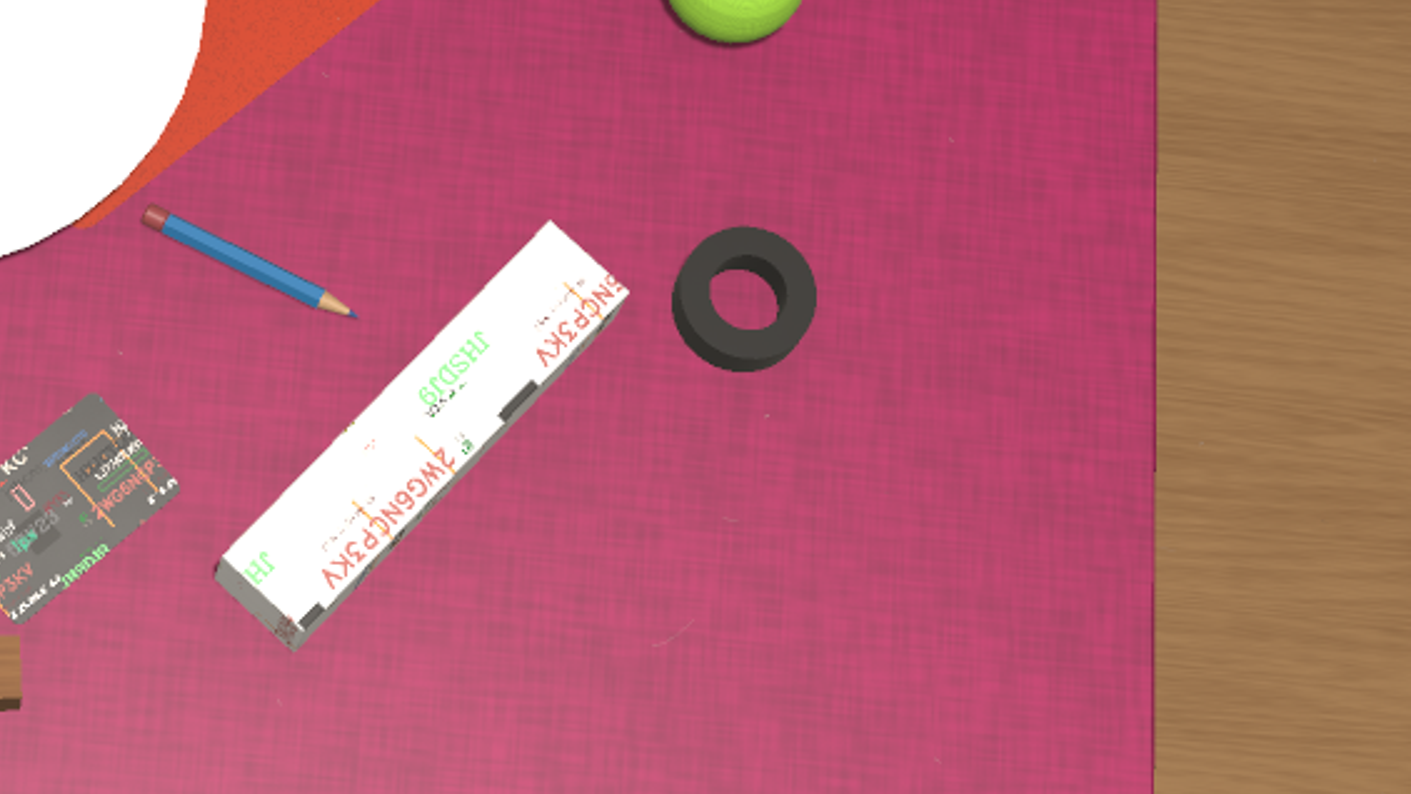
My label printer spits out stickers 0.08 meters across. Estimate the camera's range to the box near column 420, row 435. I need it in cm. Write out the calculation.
Real size ≈ 19.7 cm
Edges: (250, 613), (590, 258)
Apparent size = √((590 − 250)² + (613 − 258)²) = 492 px
Focal length ≈ 4100 px
Distance from the camera = focal length × real size / apparent size = 4100 × 19.7 / 492 = 164.2 cm
